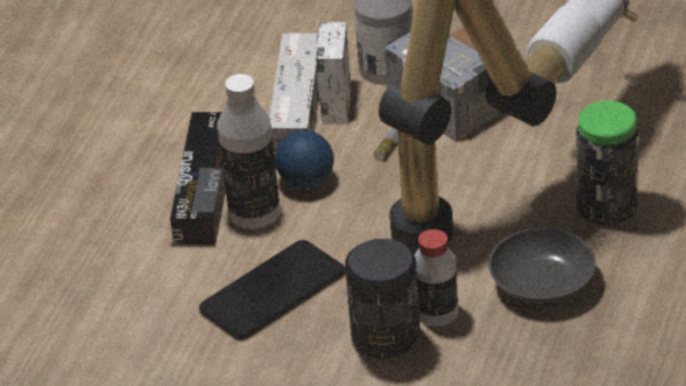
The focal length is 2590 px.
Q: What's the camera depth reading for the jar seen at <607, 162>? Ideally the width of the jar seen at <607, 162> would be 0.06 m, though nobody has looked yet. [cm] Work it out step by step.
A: Physical size ≈ 6.6 cm
Opposite edges: (577, 162), (637, 162)
Size in the image = 637 - 577 = 60 px
Depth = focal length · physical size / size in the image = 2590 · 6.6 / 60 = 284.9 cm
